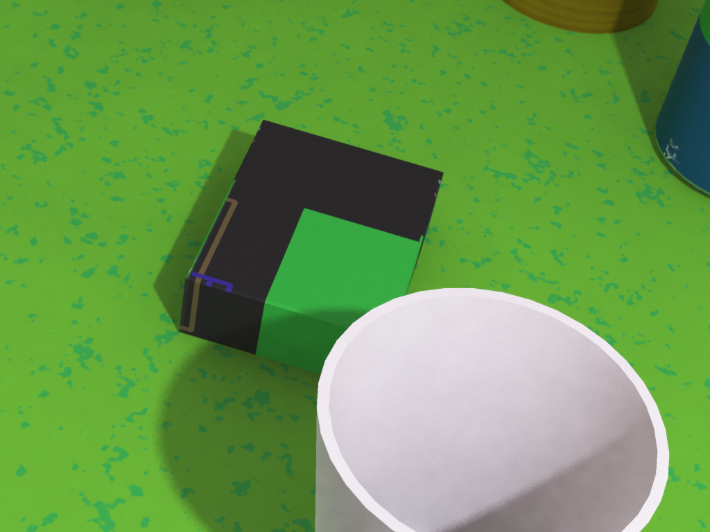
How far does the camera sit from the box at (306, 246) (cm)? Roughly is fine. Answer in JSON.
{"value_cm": 49}
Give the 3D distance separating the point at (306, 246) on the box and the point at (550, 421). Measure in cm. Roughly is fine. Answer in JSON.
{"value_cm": 12}
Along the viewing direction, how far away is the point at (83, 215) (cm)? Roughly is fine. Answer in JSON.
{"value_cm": 52}
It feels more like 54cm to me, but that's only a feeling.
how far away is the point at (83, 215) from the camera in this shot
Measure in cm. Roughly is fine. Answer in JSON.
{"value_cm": 52}
